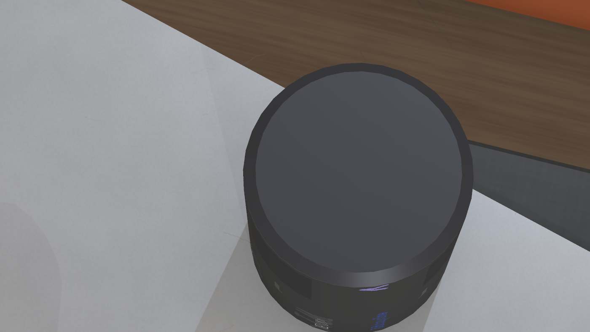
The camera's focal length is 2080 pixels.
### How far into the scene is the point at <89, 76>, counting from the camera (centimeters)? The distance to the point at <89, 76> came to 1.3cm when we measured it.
About 78.5cm, going by the photo. Is 1.3cm a typo?

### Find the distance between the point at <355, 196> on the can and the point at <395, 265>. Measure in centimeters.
Approx. 2.6cm.

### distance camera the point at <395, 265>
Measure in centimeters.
Approx. 65.6cm.

